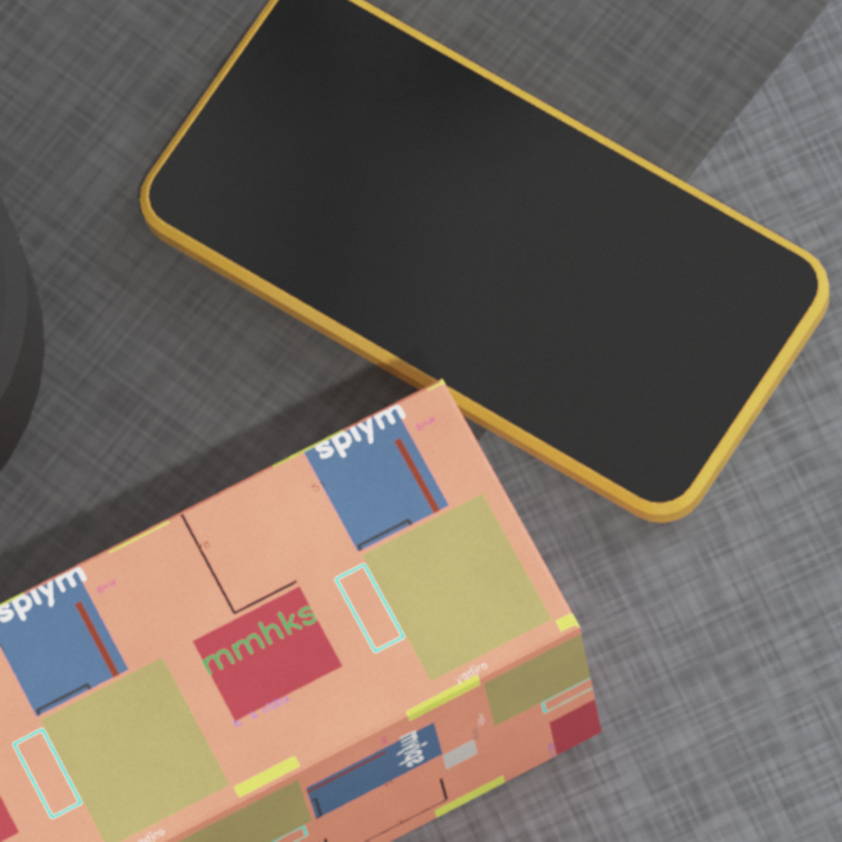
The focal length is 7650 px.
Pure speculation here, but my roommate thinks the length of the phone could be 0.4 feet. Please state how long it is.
0.5 feet
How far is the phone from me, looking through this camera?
5.4 feet
